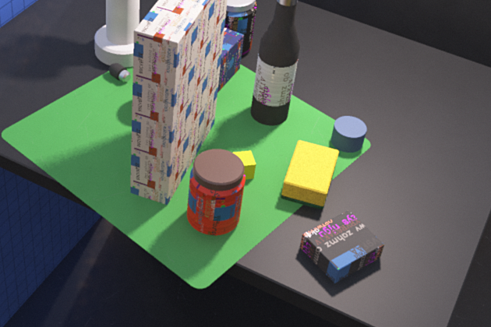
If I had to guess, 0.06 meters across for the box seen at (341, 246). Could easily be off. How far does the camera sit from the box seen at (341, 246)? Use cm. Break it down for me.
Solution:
Real size ≈ 8.7 cm
Edges: (313, 261), (368, 230)
Apparent size = √((368 − 313)² + (261 − 230)²) = 63 px
Focal length ≈ 840 px
Depth = focal length × real size ÷ apparent size = 840 × 8.7 ÷ 63 = 116.0 cm
